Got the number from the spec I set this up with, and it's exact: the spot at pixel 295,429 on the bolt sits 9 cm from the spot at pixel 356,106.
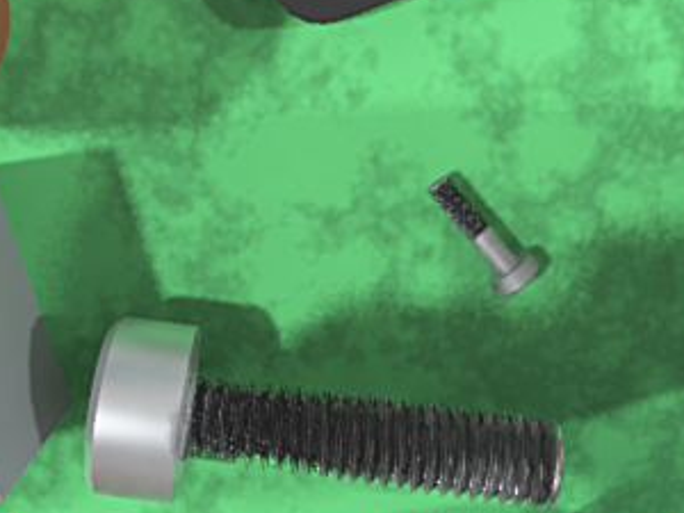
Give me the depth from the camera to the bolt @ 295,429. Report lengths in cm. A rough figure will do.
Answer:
25 cm.
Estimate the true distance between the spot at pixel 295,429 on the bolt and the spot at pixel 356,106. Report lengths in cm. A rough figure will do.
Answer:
9 cm.
